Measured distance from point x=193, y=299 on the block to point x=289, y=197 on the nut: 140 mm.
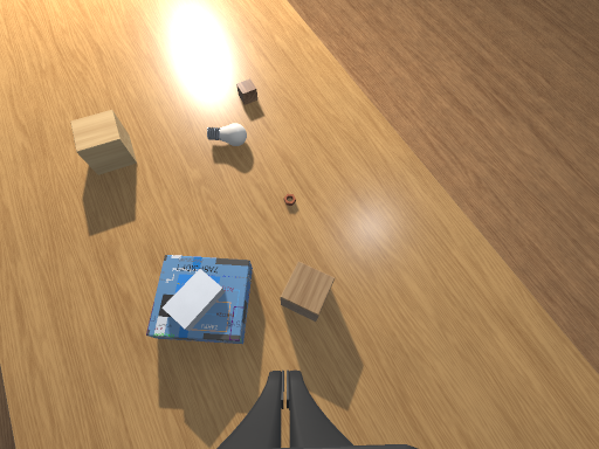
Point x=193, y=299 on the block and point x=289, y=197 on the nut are 140 mm apart.
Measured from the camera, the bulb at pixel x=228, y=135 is 353 mm away.
